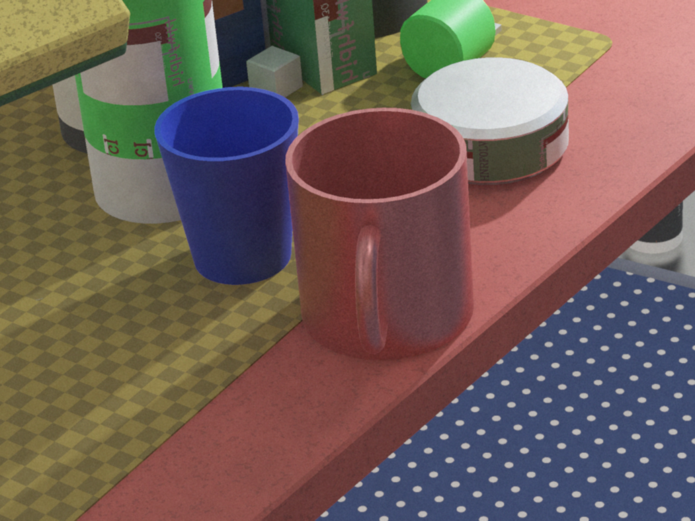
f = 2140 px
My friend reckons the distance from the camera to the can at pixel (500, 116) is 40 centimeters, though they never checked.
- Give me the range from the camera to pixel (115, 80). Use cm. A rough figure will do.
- 109 centimeters.
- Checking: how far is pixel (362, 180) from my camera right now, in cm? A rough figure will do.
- 106 centimeters.
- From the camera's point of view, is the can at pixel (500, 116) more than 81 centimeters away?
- Yes.
